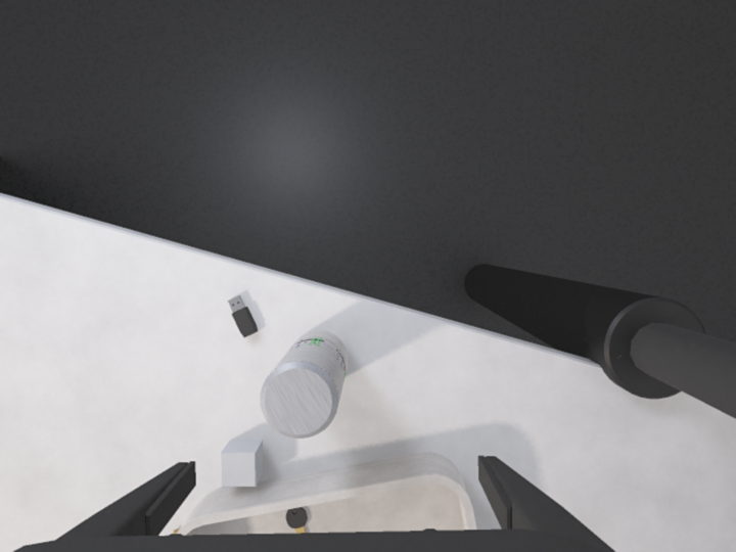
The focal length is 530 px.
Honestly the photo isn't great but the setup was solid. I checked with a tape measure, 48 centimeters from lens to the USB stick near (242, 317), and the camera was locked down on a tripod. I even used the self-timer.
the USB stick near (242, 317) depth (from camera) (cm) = 48
